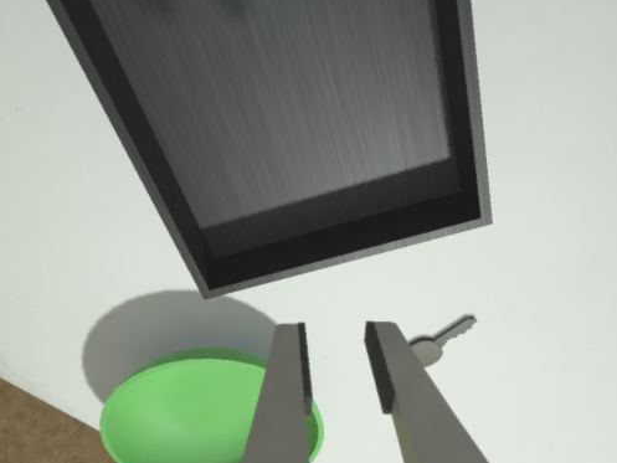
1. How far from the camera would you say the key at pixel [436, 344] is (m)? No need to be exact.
~0.25 m
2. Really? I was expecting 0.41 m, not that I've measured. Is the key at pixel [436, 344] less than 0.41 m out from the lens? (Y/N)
Y
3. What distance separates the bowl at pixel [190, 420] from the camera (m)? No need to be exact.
~0.28 m
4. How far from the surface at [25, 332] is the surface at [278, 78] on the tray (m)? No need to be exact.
~0.19 m
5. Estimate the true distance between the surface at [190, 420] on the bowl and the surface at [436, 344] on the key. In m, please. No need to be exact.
~0.15 m
